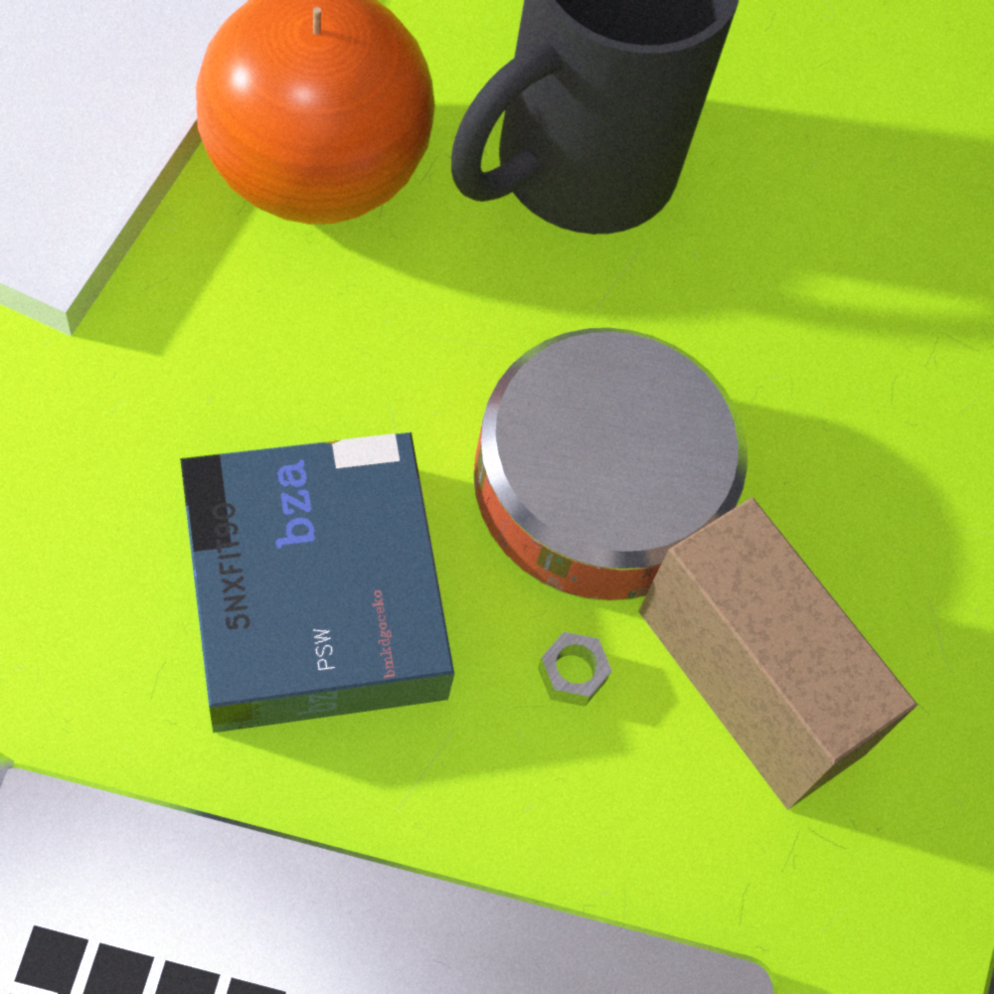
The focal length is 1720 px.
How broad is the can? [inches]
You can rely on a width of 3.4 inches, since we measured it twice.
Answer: 3.4 inches
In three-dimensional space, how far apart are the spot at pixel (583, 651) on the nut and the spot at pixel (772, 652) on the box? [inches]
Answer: 2.6 inches
